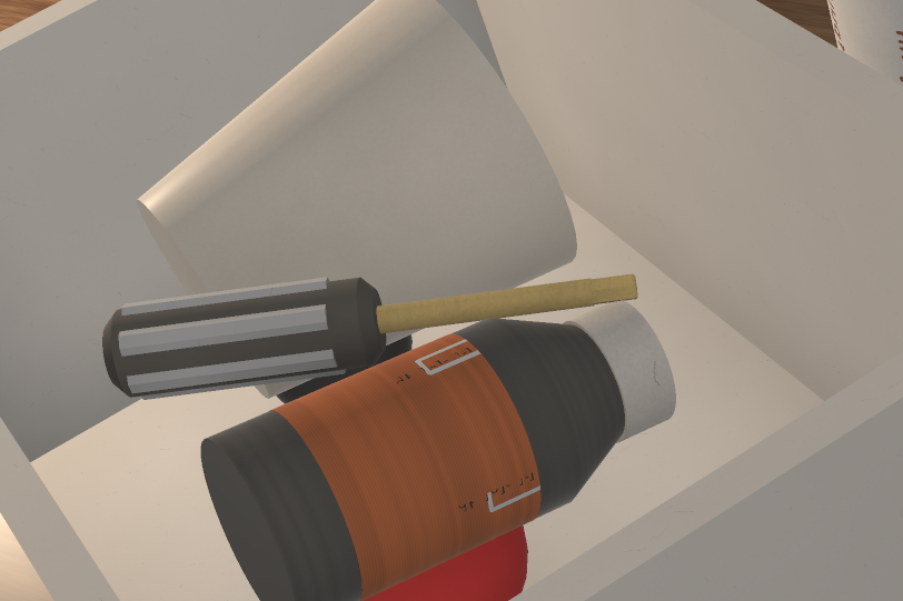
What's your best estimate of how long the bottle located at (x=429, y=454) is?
10.4 centimetres.
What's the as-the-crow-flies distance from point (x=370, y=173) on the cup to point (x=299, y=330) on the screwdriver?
5.6 centimetres.
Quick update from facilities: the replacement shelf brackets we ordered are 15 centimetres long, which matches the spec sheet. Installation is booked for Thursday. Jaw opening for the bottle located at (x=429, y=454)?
4.4 centimetres.
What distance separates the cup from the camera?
51.7 centimetres.
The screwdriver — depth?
48 centimetres.
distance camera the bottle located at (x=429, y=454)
44.9 centimetres.
